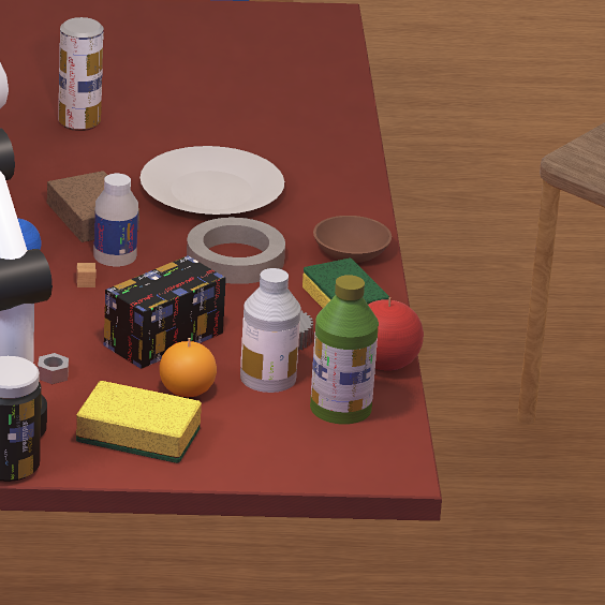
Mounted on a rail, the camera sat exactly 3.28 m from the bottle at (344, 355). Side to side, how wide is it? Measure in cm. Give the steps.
Distance = 328.0 cm (from the question)
Endpoints: (315, 347), (376, 351)
Apparent span = √((376 − 315)² + (351 − 347)²) = 61 px
Focal length ≈ 3090 px
Physical span = distance × apparent span ÷ focal length = 328.0 × 61 ÷ 3090 = 6.5 cm
